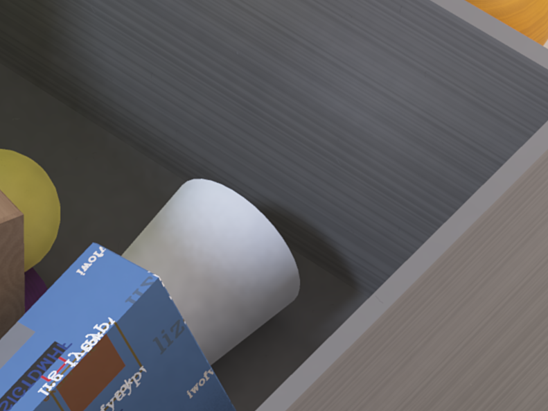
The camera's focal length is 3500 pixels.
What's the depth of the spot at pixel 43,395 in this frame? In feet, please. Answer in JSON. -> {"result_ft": 4}
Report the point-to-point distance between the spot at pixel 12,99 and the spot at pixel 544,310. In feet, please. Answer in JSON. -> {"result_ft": 1}
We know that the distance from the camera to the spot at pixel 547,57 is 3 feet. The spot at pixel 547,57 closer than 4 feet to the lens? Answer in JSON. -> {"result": true}
